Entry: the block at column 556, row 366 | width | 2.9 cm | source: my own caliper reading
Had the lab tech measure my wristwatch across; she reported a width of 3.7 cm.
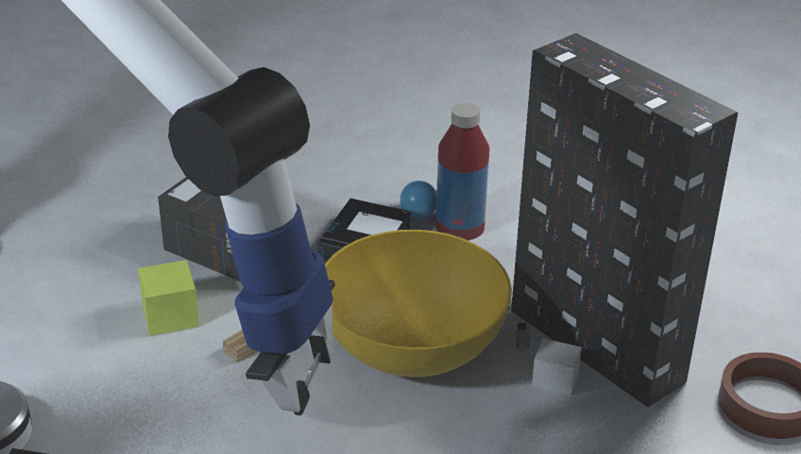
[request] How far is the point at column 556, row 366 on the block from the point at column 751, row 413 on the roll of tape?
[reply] Straight line: 13 cm.
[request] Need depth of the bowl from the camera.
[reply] Depth: 93.7 cm.
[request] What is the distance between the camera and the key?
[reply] 73.2 cm.
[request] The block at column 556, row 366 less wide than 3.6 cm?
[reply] yep
